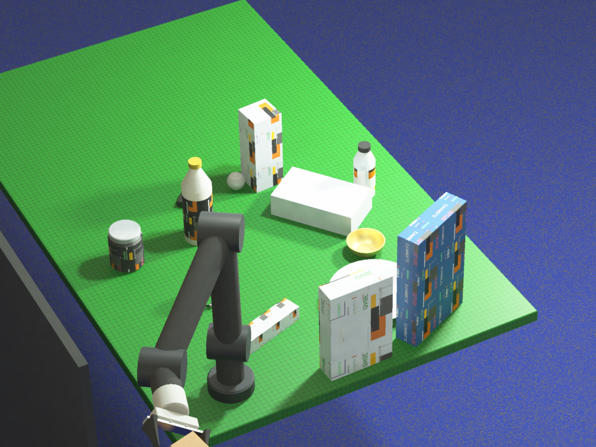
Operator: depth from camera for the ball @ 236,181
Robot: ~15.8 feet
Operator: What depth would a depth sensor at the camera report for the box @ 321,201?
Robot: ~15.5 feet
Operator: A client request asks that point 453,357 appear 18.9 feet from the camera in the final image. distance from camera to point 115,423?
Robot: ~17.6 feet
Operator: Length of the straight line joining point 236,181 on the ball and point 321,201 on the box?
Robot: ~0.8 feet
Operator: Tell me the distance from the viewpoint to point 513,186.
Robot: ~20.1 feet
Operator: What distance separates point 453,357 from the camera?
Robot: ~18.2 feet
